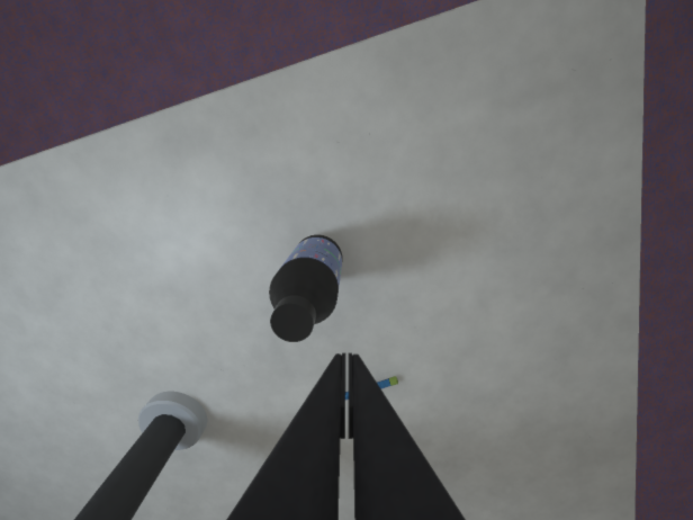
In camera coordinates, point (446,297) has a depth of 13.8 in.
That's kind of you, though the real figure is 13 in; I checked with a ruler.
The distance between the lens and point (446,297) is 13 in.
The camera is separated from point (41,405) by 15.5 in.
